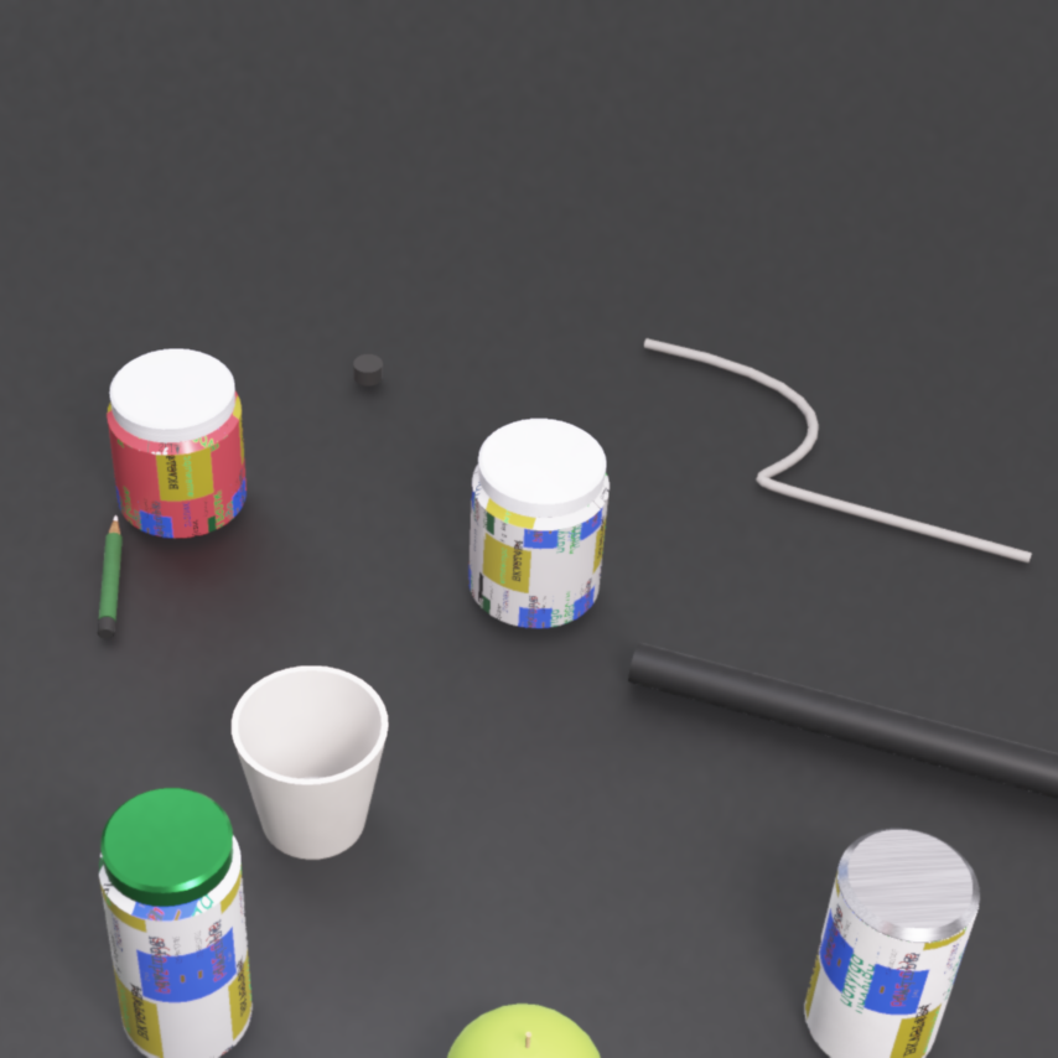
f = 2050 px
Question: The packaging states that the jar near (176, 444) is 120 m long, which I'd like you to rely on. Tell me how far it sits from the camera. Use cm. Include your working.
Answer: 120 m can't be right, so I'll go by the picture.
Physical span ≈ 11.8 cm
Opposite edges: (170, 349), (182, 536)
Span in the image = √((182 − 170)² + (536 − 349)²) = 187 px
Depth = focal length × physical span ÷ span in the image = 2050 × 11.8 ÷ 187 = 129.4 cm
